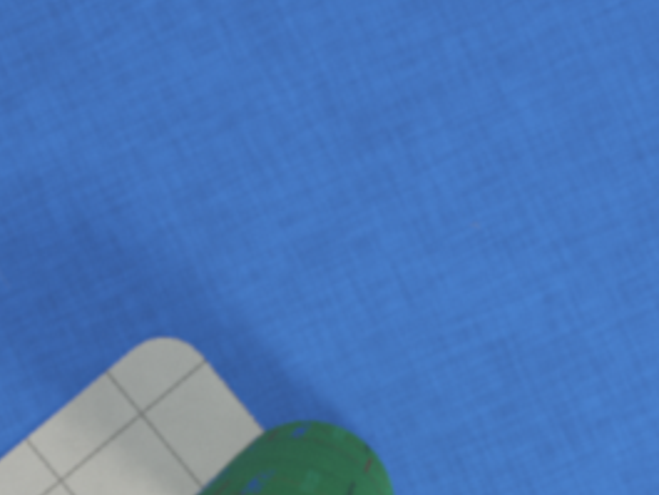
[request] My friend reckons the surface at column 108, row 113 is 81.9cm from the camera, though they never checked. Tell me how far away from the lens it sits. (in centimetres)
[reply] About 37.4 cm.
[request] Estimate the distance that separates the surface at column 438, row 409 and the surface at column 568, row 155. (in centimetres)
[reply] About 8.6 cm.
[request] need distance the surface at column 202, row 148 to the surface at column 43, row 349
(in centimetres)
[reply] About 8 cm.
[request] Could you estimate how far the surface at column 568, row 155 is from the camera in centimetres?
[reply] About 36.1 cm.
